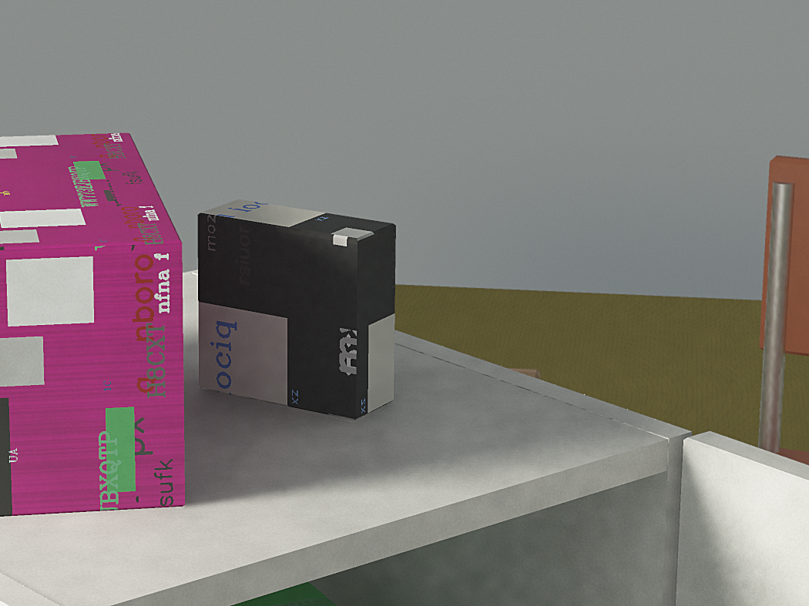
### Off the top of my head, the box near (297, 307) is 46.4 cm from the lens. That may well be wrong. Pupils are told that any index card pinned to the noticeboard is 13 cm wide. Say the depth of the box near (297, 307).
Roughly 94.8 cm.

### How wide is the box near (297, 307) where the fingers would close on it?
Roughly 7.7 cm.

